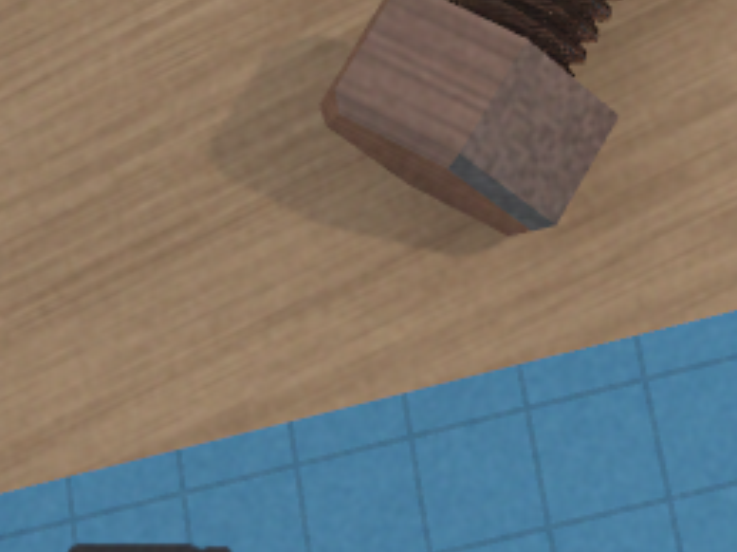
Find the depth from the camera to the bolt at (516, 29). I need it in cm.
roughly 25.1 cm
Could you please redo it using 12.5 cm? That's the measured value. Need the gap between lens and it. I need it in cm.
12.5 cm
